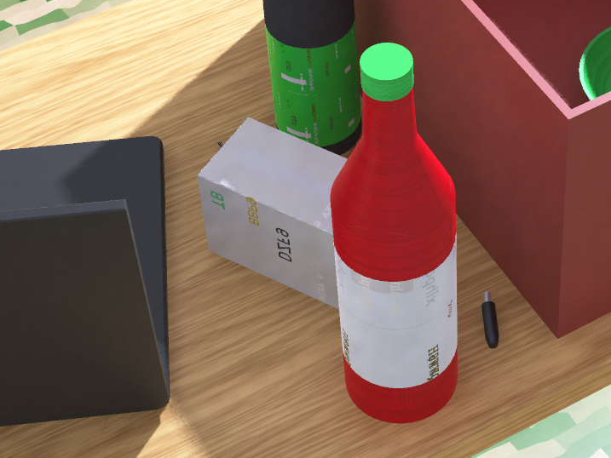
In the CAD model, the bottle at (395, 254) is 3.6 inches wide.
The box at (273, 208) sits 63.4 inches from the camera.
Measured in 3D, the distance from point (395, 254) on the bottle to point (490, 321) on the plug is 9.4 inches.
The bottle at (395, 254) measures 3.6 inches across.
